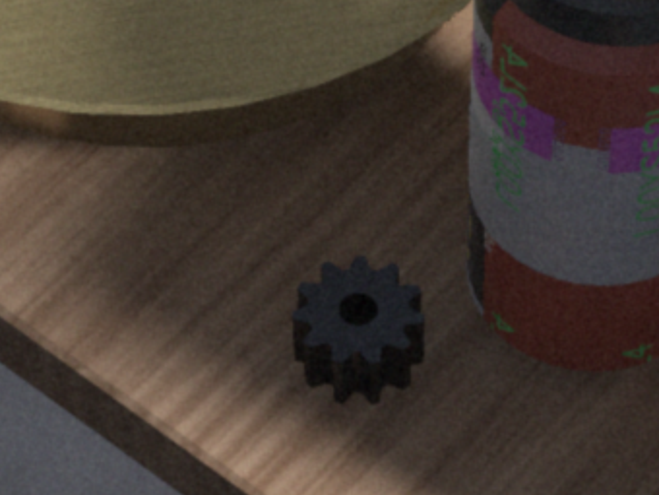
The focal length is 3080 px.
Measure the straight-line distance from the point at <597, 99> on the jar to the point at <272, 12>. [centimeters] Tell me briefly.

They're about 18.4 centimeters apart.

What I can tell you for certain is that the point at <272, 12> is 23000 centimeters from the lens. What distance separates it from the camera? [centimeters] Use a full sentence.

Roughly 86.3 centimeters. The 23000 centimeters figure must have the wrong number or unit.

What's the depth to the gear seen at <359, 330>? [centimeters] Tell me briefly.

It's roughly 78.2 centimeters from the lens.

